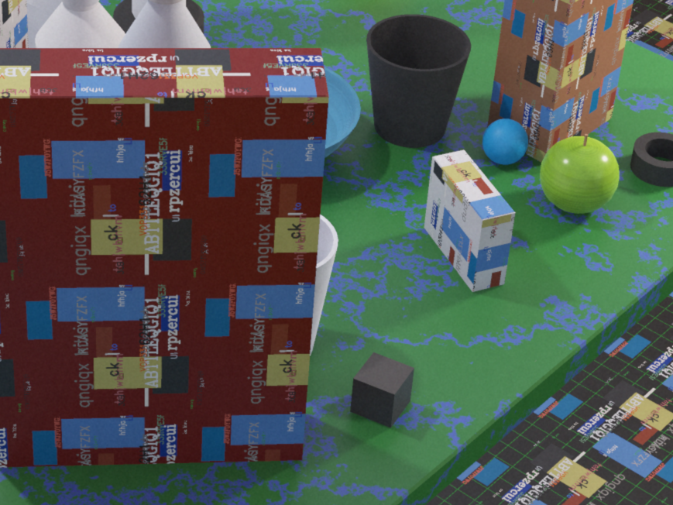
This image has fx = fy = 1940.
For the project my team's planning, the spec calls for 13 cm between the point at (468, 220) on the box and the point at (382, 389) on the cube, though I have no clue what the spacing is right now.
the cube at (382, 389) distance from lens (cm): 132.5
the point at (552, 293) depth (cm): 146.8
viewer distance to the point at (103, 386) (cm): 125.1
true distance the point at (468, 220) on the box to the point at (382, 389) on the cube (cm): 17.8
